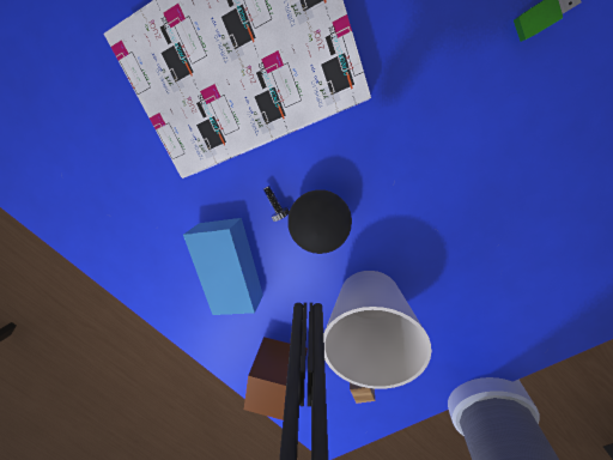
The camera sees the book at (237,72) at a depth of 20.7 centimeters.
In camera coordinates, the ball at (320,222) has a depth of 21.8 centimeters.
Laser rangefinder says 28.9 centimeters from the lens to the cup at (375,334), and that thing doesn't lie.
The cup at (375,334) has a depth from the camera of 28.9 centimeters.
